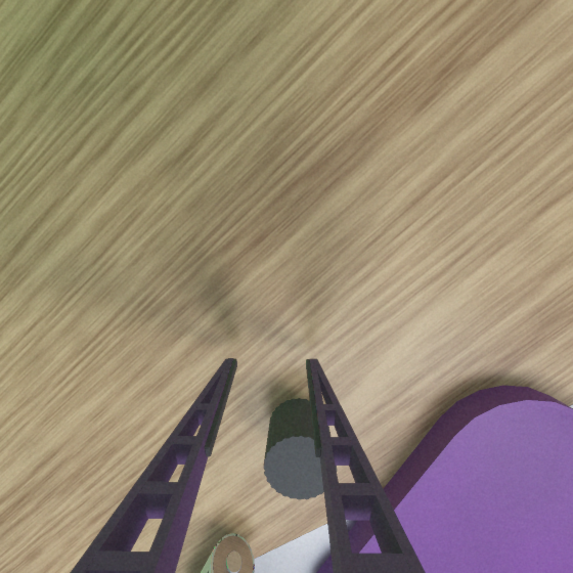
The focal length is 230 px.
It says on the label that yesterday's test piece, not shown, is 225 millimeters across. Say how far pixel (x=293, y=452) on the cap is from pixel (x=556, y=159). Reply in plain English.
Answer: Measured in 3D, the distance from pixel (x=293, y=452) on the cap to pixel (x=556, y=159) is 177 millimeters.
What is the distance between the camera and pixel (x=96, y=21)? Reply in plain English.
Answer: The z-distance from the camera to pixel (x=96, y=21) is 100 millimeters.
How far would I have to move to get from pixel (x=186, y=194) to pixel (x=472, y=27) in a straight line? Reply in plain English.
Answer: Between pixel (x=186, y=194) and pixel (x=472, y=27), the distance is 144 millimeters.
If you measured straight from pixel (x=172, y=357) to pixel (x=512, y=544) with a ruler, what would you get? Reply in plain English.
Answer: A straight line from pixel (x=172, y=357) to pixel (x=512, y=544) would be 221 millimeters long.
